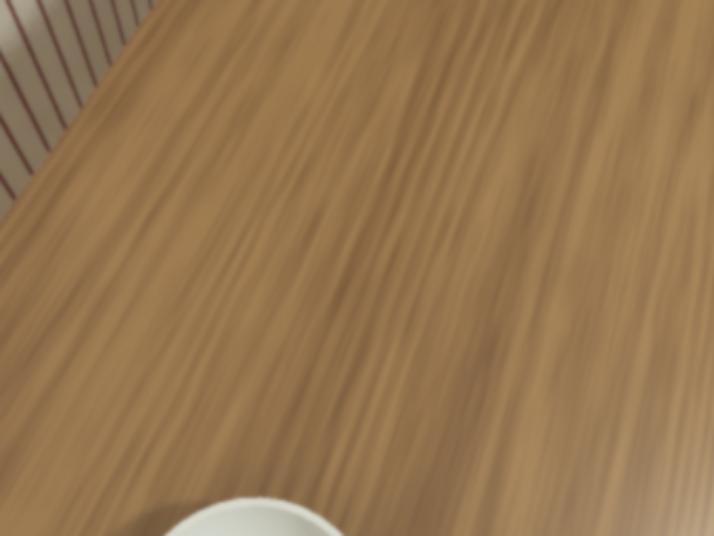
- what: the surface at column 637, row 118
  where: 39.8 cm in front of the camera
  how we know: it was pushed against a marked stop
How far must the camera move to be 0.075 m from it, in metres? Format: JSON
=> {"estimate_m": 0.323}
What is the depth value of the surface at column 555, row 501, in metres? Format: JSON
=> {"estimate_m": 0.293}
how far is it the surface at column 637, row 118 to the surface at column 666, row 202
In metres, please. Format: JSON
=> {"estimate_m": 0.056}
